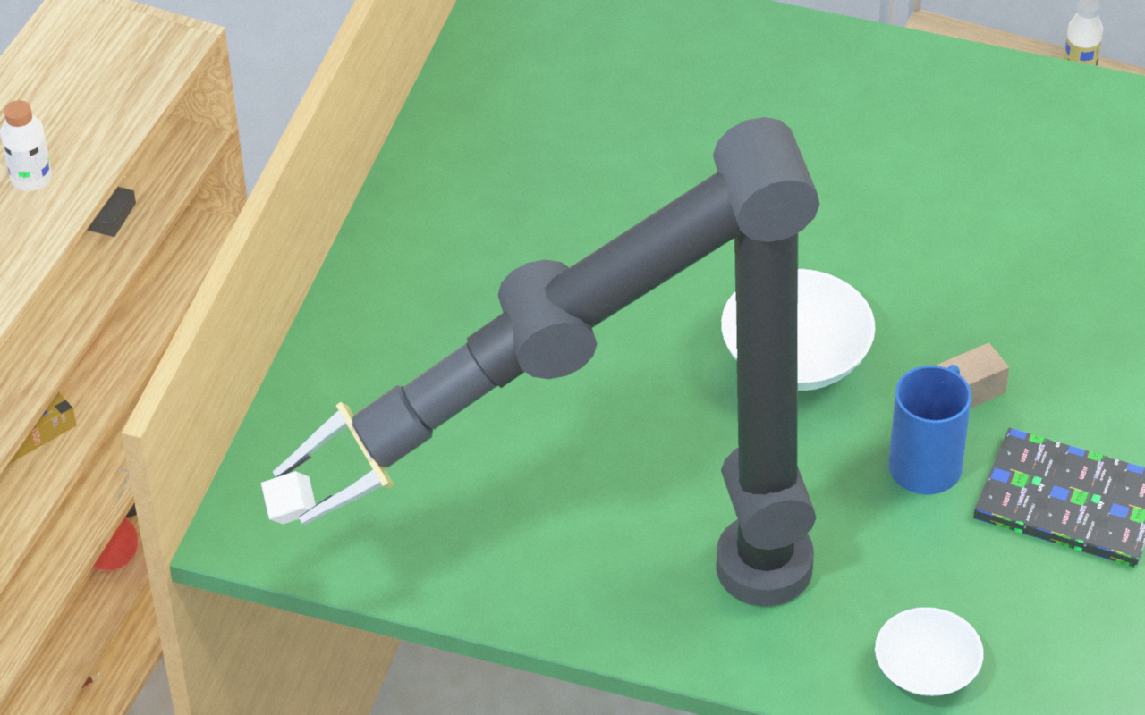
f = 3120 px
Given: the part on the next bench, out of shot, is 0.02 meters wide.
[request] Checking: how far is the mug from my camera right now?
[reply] Somewhere near 3.13 meters.
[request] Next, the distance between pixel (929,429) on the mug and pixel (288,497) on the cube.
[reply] Roughly 0.68 meters.
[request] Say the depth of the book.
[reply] 3.19 meters, roughly.
